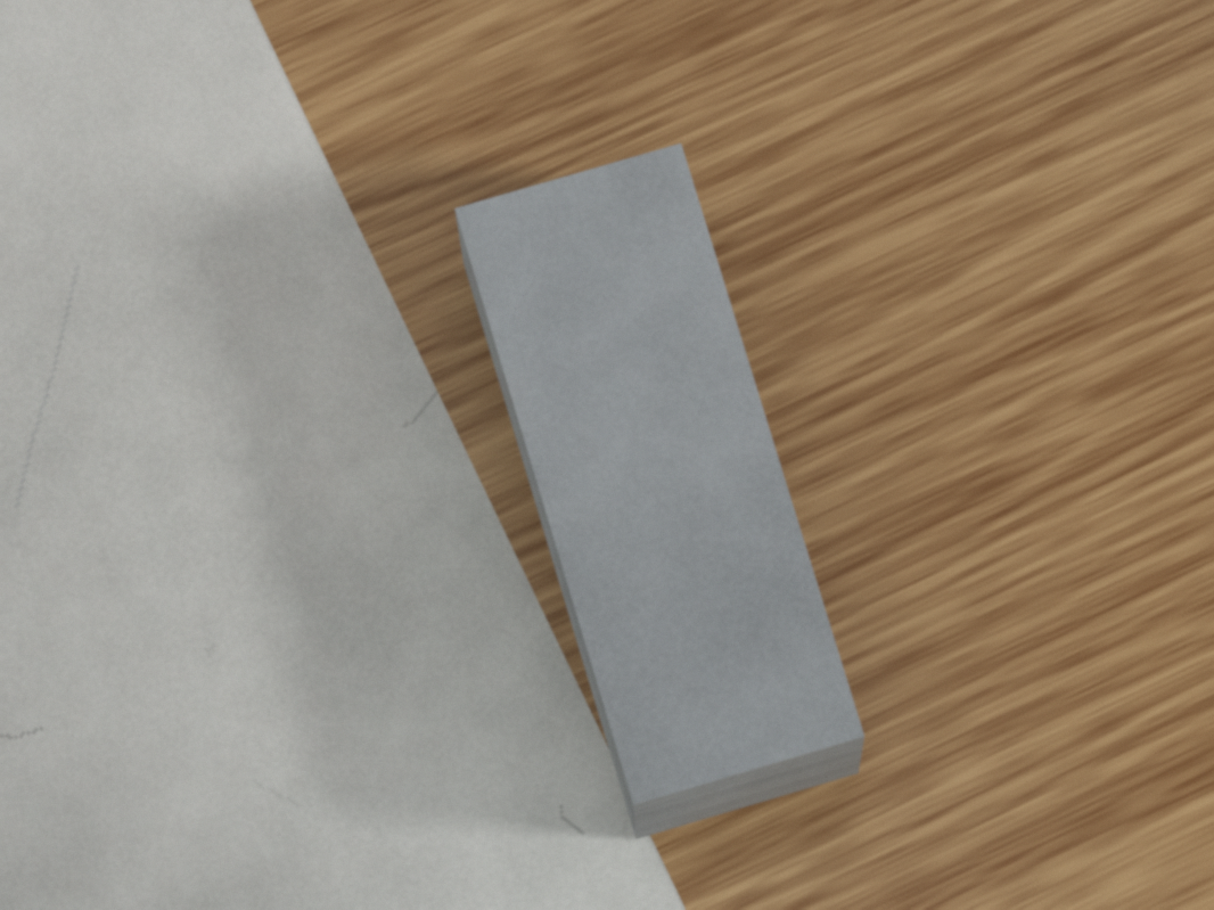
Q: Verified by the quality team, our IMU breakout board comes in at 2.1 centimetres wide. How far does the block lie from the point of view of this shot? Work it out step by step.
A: Physical size ≈ 4.0 cm
Opposite edges: (543, 524), (777, 454)
Size in the image = √((777 - 543)² + (524 - 454)²) = 244 px
Focal length ≈ 5790 px
Distance from the camera = focal length × physical size / size in the image = 5790 × 4.0 / 244 = 94.9 cm
